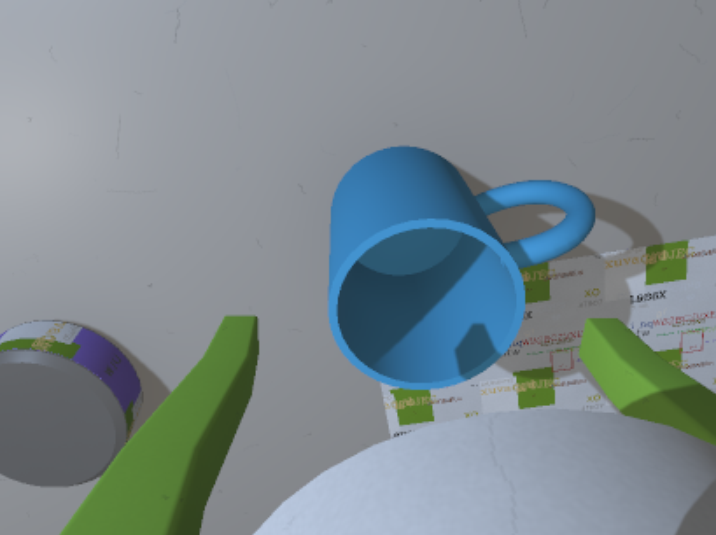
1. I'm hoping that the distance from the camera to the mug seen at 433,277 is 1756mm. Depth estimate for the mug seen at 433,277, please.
285mm
